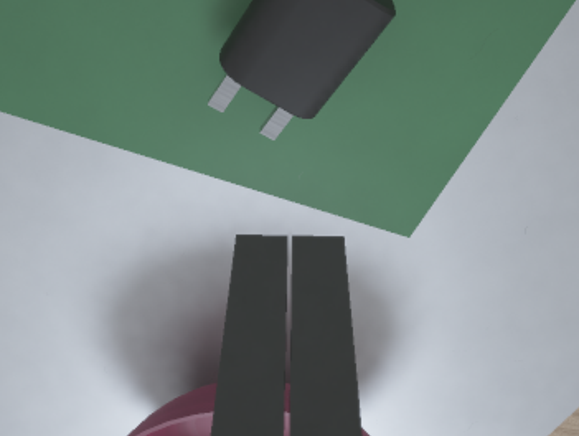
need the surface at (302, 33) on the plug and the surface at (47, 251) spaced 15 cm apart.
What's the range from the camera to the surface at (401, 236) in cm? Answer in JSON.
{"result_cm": 27.7}

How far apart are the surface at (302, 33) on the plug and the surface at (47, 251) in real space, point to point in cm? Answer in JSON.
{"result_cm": 16.5}

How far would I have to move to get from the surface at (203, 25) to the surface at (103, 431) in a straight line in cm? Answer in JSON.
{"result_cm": 26.9}

